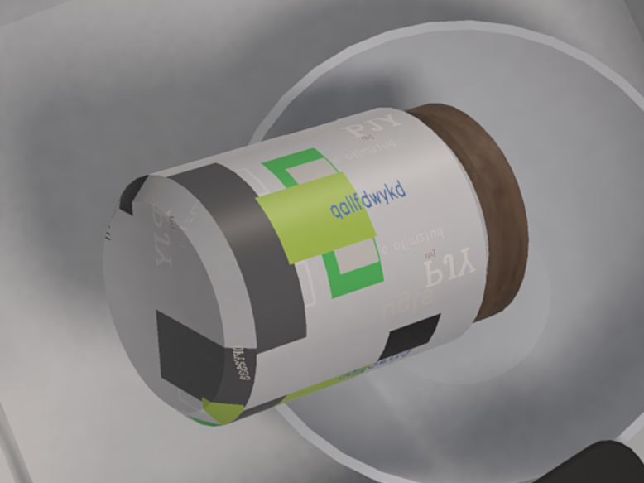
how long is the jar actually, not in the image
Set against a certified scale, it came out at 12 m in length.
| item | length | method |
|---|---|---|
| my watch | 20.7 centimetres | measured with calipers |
I think there's been a mix-up: it looks like 12 centimetres, not 12 m.
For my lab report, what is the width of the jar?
7 centimetres
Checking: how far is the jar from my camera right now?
67.2 centimetres
